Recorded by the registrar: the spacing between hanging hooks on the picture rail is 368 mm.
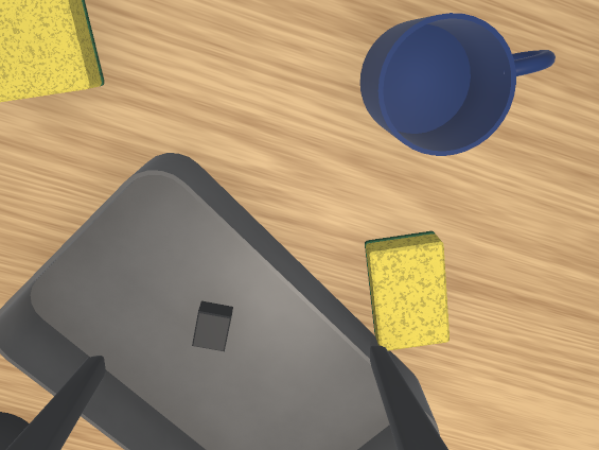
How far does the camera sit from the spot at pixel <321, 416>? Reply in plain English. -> Somewhere near 478 mm.
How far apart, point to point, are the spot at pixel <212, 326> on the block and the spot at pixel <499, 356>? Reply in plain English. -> Close to 248 mm.
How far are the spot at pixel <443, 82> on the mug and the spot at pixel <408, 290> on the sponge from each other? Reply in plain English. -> Close to 156 mm.
